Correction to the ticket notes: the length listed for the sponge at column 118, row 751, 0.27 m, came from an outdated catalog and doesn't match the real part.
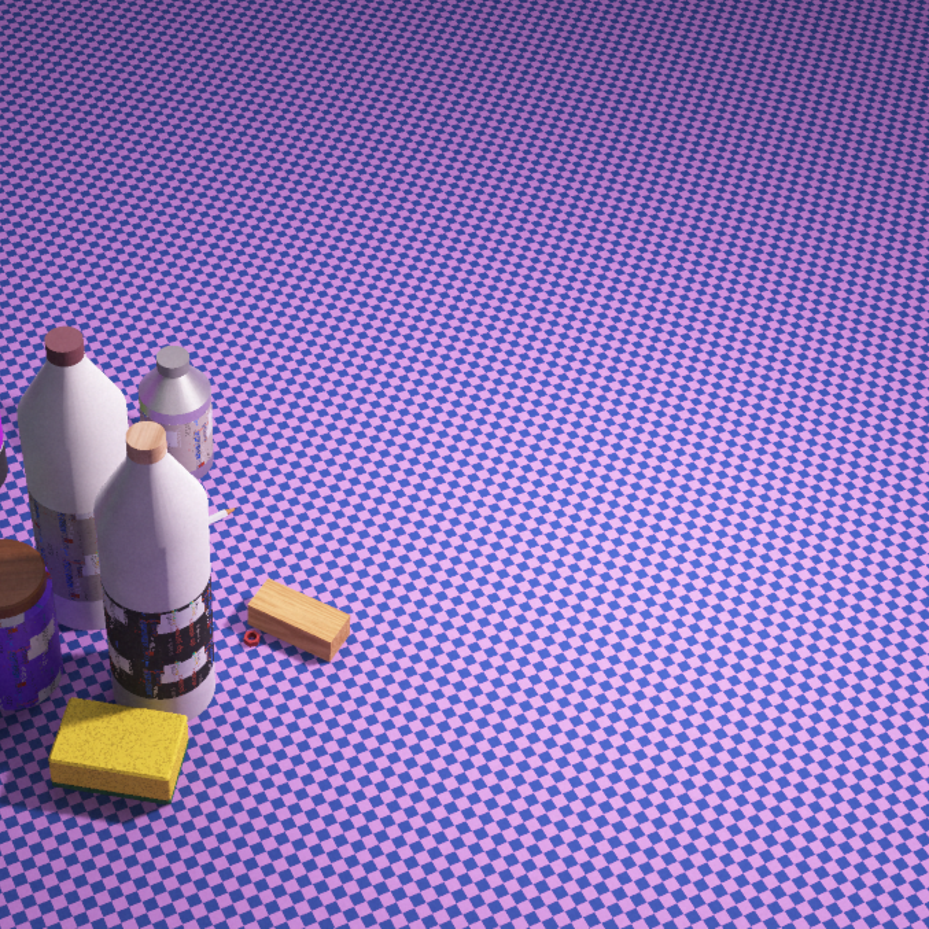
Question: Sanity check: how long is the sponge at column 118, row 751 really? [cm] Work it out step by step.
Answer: Depth ≈ 152.6 cm
Opposite edges: (55, 740), (183, 761)
Size in the image = √((183 - 55)² + (761 - 740)²) = 130 px
Focal length ≈ 1880 px
Physical size = depth × size in the image / focal length = 152.6 × 130 / 1880 = 10.6 cm
